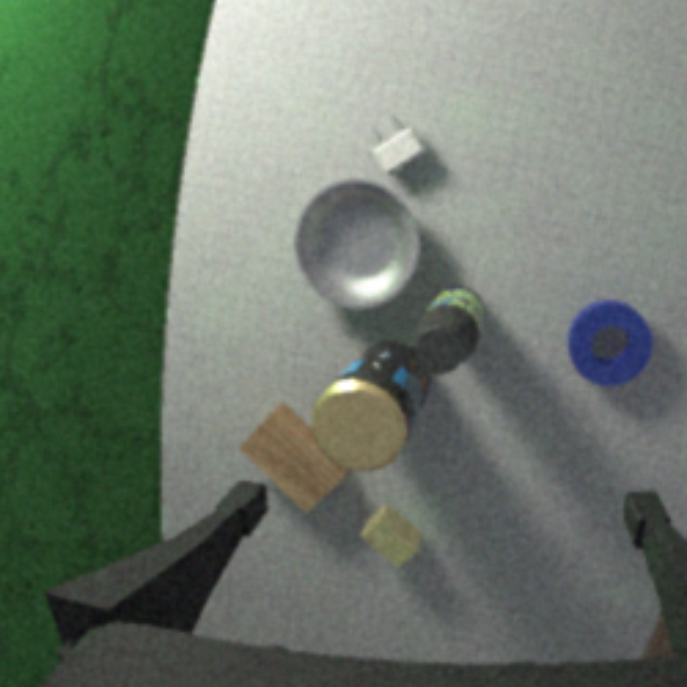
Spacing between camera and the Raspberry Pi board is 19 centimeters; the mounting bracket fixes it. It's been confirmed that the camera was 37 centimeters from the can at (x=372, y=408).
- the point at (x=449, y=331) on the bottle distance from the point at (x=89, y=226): 53.2 centimeters
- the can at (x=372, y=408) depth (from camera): 37 centimeters
